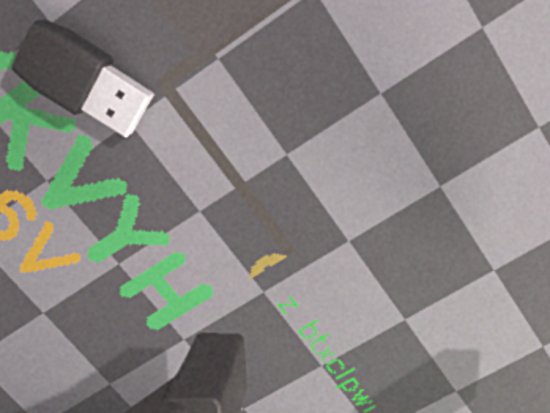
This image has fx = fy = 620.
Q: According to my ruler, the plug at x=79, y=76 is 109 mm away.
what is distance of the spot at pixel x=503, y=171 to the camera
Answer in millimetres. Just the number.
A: 109
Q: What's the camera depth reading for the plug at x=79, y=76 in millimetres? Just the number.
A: 109
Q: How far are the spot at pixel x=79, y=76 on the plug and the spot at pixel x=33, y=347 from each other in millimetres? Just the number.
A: 61
